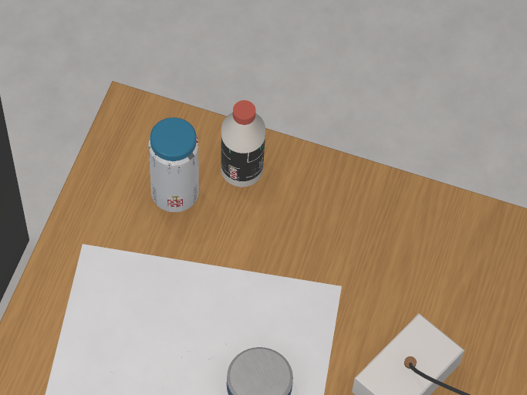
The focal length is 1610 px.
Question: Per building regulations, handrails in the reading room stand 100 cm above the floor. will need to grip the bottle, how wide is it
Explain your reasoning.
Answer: Depth ≈ 214.2 cm
Edges: (222, 142), (264, 144)
Size in the image = √((264 - 222)² + (144 - 142)²) = 42 px
Real size = depth · size in the image / focal length = 214.2 · 42 / 1610 = 5.6 cm
